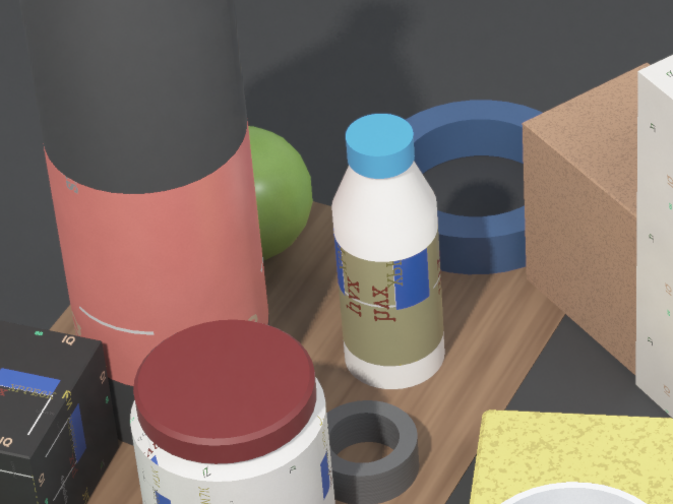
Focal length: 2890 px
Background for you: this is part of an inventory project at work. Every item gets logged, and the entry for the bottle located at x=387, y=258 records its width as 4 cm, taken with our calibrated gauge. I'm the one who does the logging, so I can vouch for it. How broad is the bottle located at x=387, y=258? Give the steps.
True size = 4.0 cm, as given
So the width is 4.0 cm.
